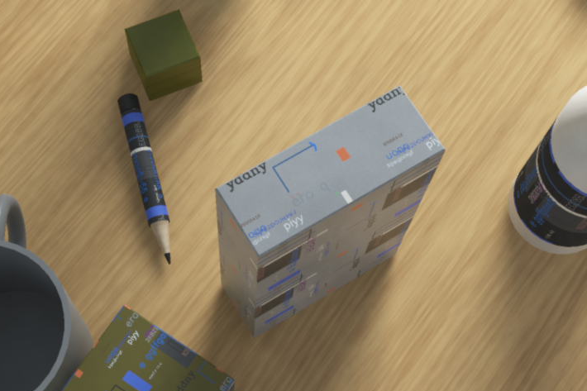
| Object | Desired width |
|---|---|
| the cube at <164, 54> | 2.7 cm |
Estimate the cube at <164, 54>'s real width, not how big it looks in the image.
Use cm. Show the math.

Depth ≈ 64.2 cm
Edge pixels: (135, 65), (194, 43)
Apparent size = √((194 − 135)² + (65 − 43)²) = 63 px
Focal length ≈ 1080 px
True size = depth × apparent size ÷ focal length = 64.2 × 63 ÷ 1080 = 3.7 cm
